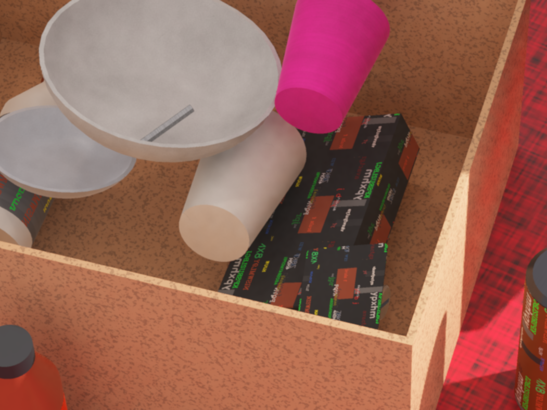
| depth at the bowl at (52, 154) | 1.44 m |
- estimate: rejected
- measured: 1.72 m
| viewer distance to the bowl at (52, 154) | 1.72 m |
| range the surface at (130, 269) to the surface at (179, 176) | 0.1 m |
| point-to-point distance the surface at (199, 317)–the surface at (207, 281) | 0.23 m |
